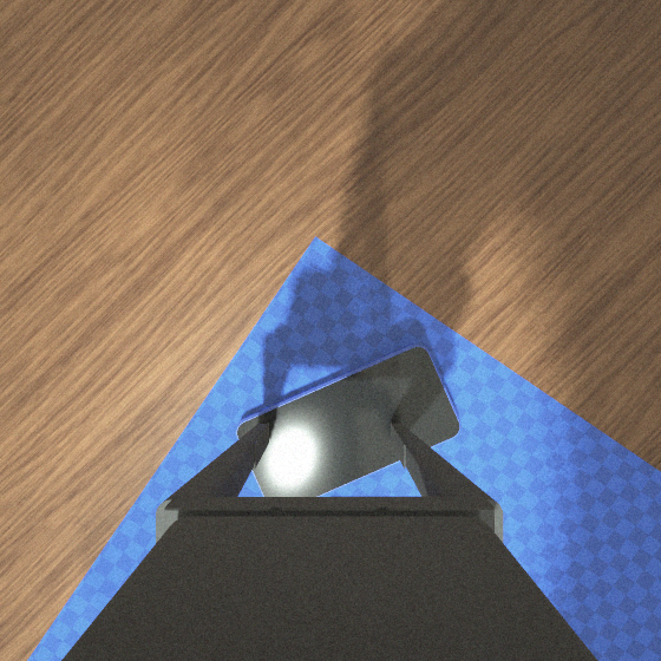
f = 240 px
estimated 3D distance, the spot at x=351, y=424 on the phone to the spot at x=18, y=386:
0.23 m
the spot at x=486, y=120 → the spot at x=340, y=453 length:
0.25 m
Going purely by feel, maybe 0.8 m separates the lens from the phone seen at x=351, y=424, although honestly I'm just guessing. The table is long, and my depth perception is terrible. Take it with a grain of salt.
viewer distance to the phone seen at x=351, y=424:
0.16 m
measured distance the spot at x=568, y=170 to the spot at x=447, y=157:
0.08 m
